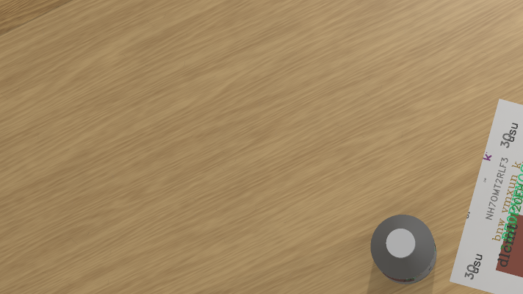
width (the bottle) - 7 cm
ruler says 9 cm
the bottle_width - 9 cm
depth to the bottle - 347 cm
